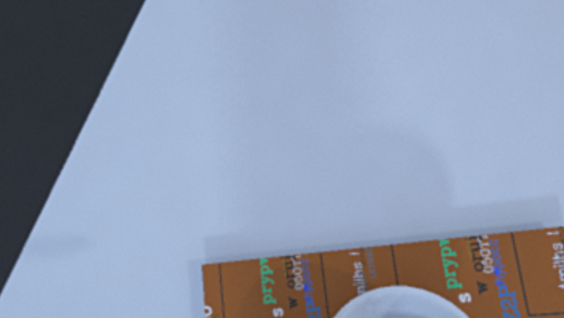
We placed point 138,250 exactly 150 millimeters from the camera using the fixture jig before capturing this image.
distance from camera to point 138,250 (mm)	150
